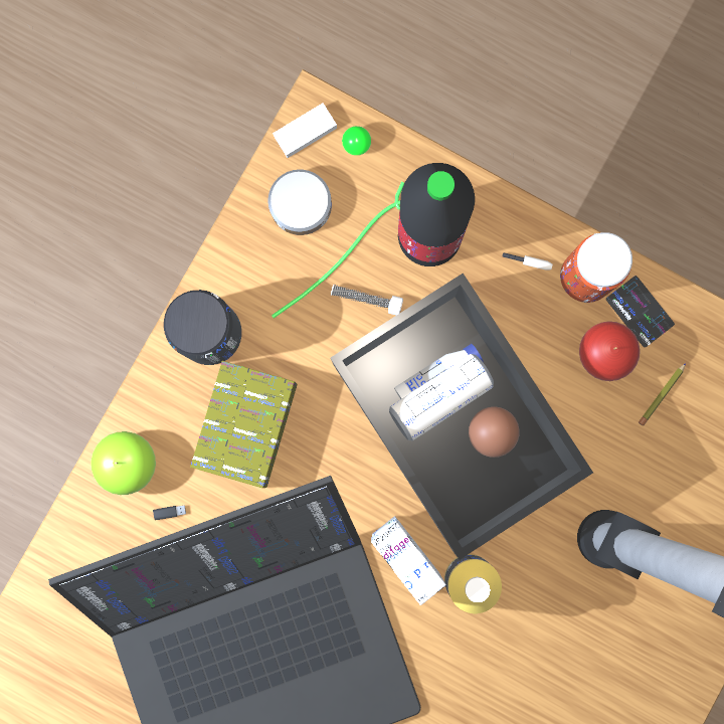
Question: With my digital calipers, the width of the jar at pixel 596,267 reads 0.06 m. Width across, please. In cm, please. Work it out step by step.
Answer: Real size = 6.0 cm (from the question)
There's nothing to calculate: the width is 6.0 cm.
